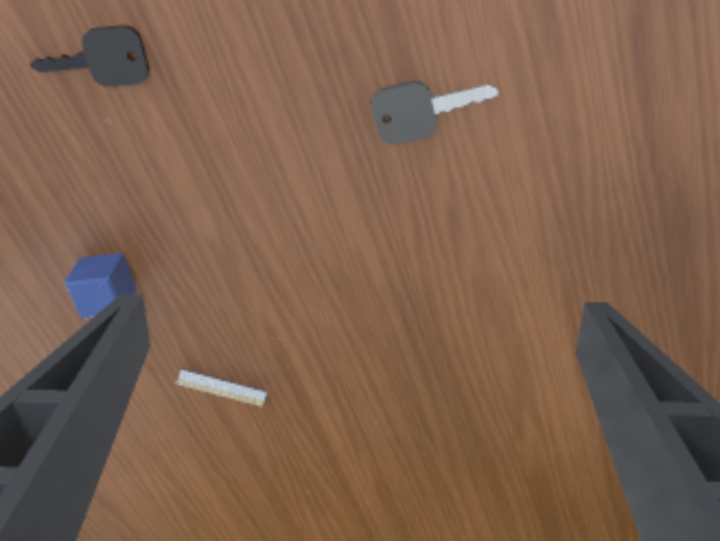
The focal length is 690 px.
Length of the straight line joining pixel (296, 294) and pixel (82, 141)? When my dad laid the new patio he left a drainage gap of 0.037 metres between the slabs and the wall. 0.119 metres
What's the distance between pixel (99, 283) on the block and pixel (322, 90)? 0.132 metres
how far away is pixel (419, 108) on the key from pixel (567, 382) 0.173 metres
